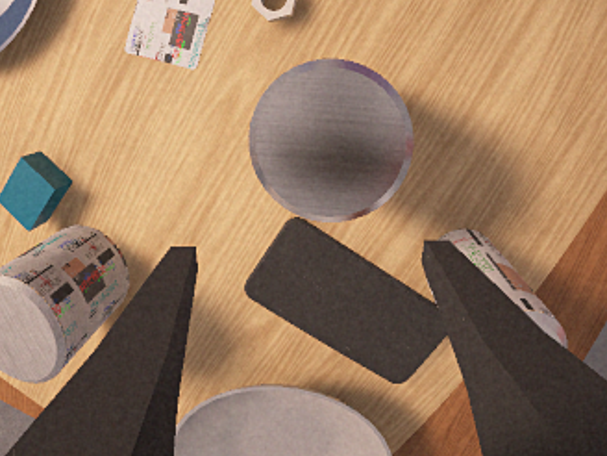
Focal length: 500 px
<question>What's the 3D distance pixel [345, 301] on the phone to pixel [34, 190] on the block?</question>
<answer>234 millimeters</answer>
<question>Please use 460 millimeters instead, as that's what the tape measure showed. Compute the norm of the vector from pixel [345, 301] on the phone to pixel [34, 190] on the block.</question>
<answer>460 millimeters</answer>
